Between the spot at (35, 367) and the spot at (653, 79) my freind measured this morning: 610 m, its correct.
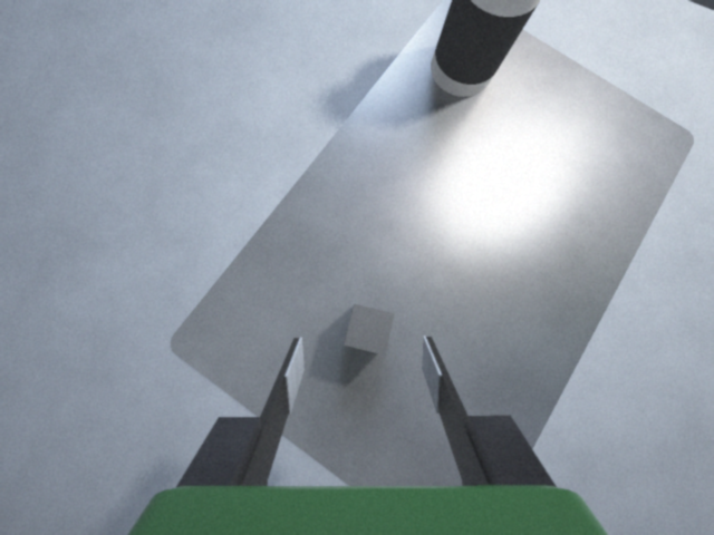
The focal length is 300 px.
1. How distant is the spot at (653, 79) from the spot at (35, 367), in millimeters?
I think there's been a mix-up: it looks like 609 mm, not 610 m.
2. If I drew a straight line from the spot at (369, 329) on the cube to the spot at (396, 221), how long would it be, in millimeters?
roughly 101 mm
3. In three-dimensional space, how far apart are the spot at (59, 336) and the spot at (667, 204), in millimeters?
roughly 534 mm
